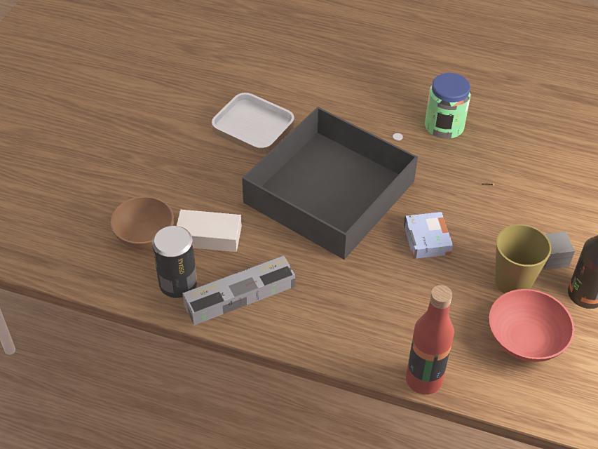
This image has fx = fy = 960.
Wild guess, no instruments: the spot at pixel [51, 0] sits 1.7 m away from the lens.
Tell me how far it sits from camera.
2.2 m

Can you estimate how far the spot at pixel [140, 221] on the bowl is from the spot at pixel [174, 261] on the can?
0.2 m

